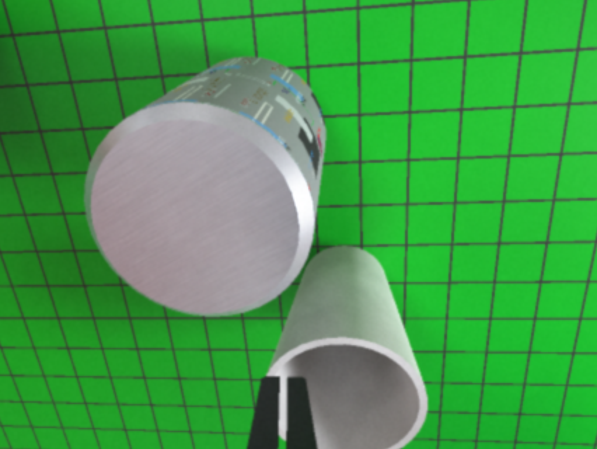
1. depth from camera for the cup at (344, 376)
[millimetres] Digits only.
254
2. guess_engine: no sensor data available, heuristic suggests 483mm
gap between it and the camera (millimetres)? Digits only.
254
